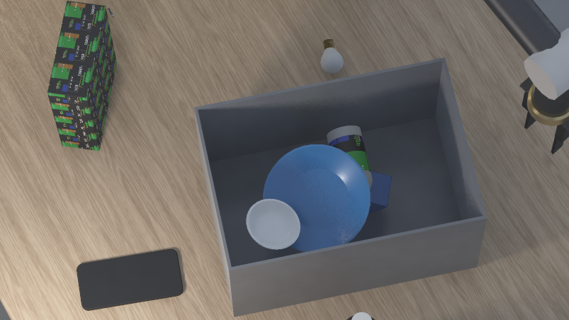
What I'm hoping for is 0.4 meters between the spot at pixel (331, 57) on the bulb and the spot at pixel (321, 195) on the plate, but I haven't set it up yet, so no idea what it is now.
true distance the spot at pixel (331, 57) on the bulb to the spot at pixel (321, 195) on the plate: 0.3 meters
